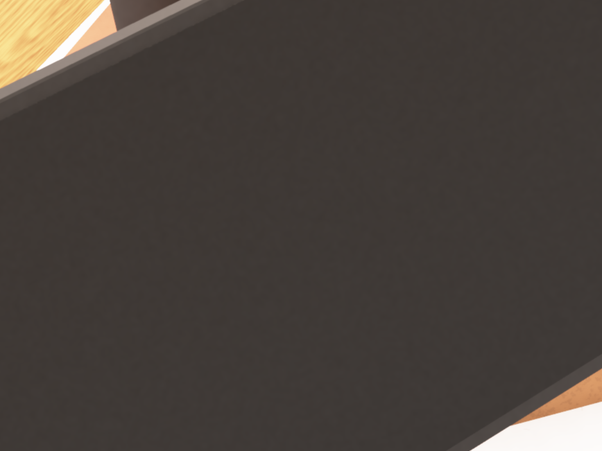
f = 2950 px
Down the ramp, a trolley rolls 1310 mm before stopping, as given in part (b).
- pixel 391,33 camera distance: 1304 mm
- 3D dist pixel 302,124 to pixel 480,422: 264 mm
